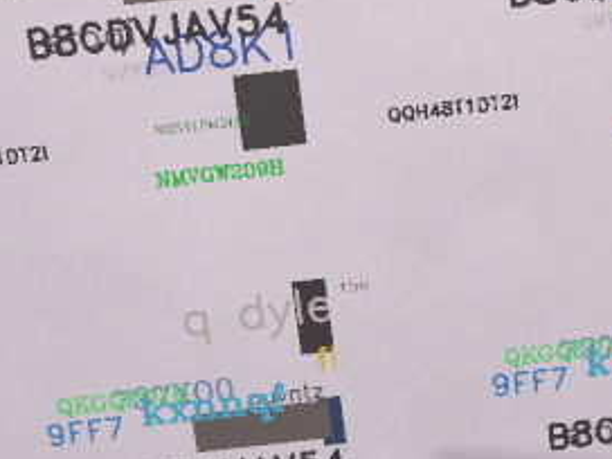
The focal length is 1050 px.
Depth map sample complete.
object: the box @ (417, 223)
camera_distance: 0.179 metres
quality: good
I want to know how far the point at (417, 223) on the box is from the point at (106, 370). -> 0.06 metres
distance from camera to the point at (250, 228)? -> It's 0.182 metres away.
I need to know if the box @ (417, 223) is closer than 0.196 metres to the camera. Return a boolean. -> True
